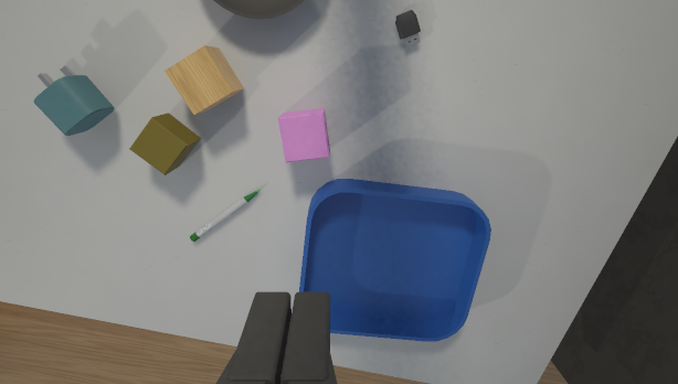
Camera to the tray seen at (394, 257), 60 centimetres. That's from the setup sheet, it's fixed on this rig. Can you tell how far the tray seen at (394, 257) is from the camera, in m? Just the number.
0.6

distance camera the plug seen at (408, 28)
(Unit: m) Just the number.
0.484

